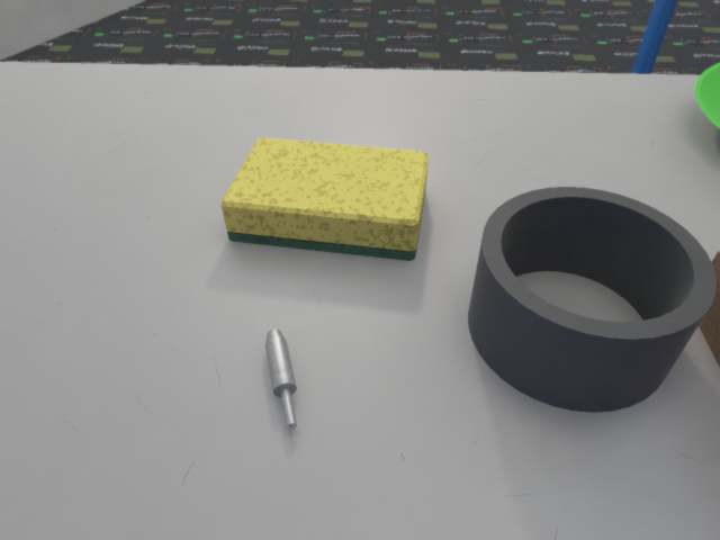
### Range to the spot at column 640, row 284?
267 millimetres

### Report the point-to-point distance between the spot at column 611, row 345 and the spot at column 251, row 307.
162 millimetres

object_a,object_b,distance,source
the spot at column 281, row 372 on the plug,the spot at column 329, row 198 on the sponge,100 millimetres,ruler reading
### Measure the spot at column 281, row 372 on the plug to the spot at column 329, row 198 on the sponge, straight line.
100 millimetres

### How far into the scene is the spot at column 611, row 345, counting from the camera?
202 millimetres

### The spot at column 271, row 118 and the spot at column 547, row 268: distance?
225 millimetres

